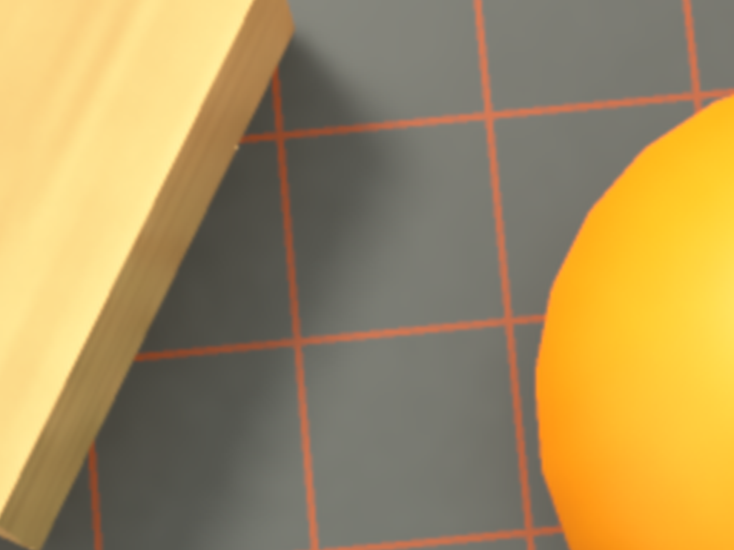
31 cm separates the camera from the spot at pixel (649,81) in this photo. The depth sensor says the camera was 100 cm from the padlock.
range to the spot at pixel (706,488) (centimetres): 26
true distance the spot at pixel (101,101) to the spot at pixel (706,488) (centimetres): 6
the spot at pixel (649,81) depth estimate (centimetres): 31
